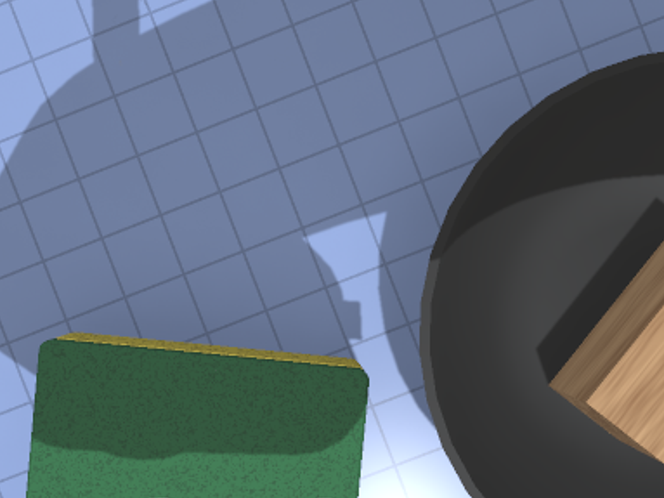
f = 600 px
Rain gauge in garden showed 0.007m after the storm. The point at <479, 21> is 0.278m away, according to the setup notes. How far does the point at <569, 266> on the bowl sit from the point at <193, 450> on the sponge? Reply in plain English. The distance from the point at <193, 450> on the sponge to the point at <569, 266> on the bowl is 0.178m.
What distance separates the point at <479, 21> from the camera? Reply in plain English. The distance from the camera to the point at <479, 21> is 0.278m.
